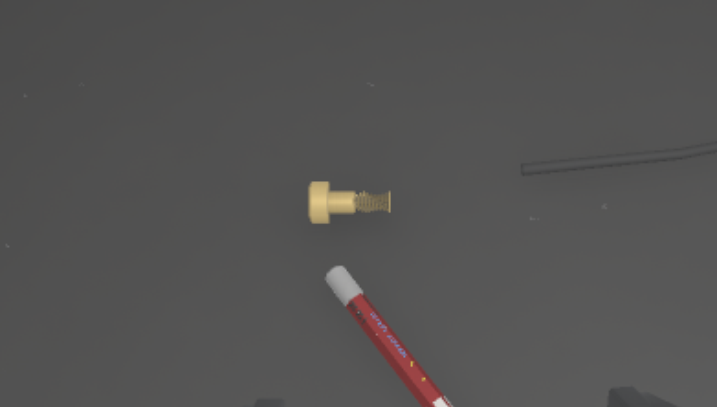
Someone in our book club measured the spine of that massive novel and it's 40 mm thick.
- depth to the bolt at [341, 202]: 230 mm
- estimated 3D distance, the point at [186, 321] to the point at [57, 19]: 189 mm
